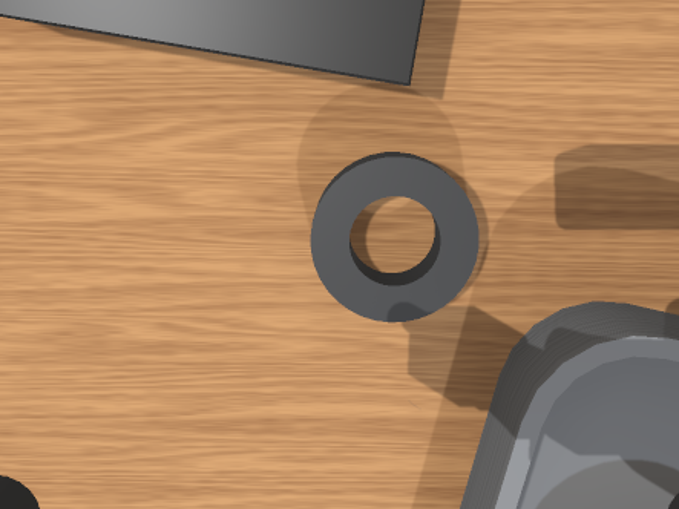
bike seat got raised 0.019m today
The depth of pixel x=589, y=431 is 0.302m.
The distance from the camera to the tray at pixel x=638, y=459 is 0.305m.
